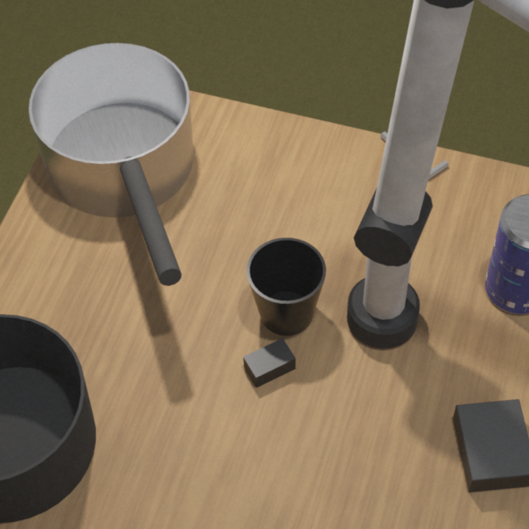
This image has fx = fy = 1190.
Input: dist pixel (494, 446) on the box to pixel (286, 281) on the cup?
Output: 269 mm
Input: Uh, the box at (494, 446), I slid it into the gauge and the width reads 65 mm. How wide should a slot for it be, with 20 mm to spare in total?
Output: 85 mm
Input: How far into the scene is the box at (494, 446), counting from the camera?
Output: 1100 mm
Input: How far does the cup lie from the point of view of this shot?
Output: 1217 mm
